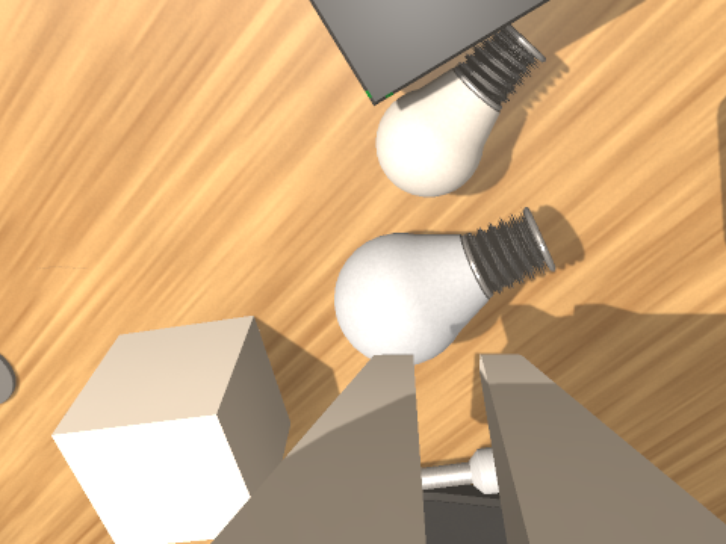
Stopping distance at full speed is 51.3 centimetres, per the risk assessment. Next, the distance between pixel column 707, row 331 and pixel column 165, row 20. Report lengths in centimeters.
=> Measured in 3D, the distance from pixel column 707, row 331 to pixel column 165, row 20 is 16.2 centimetres.
